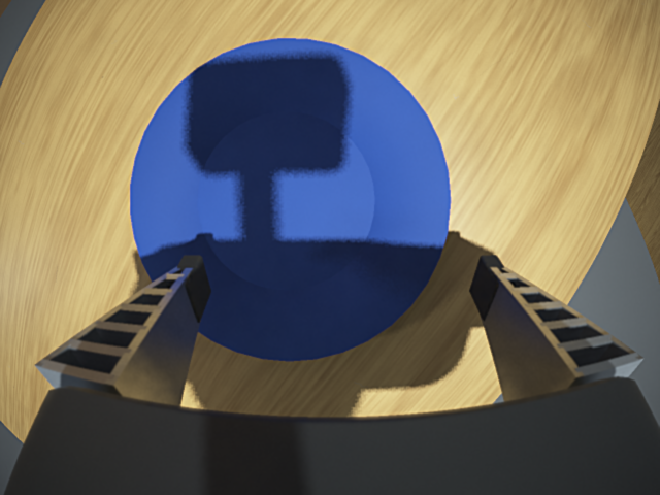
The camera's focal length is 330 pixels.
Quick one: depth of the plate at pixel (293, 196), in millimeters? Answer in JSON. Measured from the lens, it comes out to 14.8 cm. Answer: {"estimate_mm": 148}
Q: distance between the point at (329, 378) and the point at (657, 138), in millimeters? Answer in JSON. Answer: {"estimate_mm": 1458}
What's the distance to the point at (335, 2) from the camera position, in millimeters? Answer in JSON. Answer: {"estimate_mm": 135}
